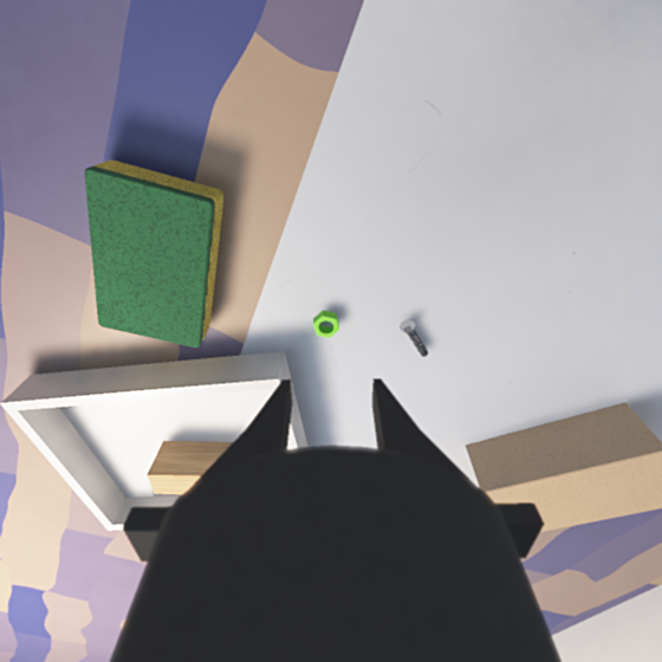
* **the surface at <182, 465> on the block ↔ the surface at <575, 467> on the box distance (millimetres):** 304
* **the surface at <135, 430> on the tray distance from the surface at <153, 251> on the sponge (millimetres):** 187
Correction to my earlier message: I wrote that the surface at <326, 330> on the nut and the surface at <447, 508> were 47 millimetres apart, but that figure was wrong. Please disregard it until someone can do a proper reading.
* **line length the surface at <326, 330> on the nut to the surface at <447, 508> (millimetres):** 205
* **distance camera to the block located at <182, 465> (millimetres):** 311
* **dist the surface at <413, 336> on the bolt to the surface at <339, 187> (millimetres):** 110
